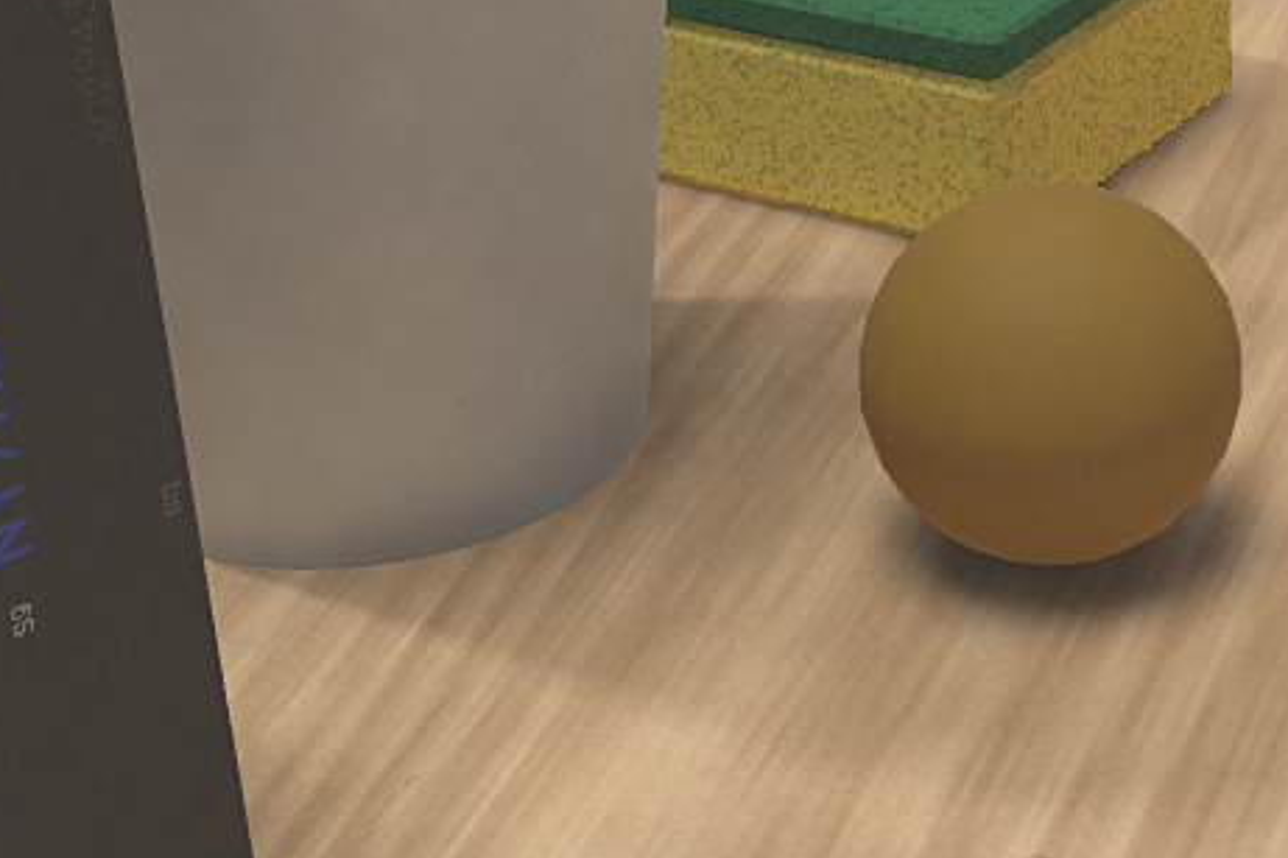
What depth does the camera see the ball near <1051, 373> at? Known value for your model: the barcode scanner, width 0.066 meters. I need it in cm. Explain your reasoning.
Real span ≈ 3.8 cm
Opposite edges: (915, 507), (1184, 239)
Span in pixels = sqrt((1184 - 915)^2 + (507 - 239)^2) = 380 px
Focal length ≈ 3730 px
Depth = focal length * real span / span in pixels = 3730 * 3.8 / 380 = 37.3 cm
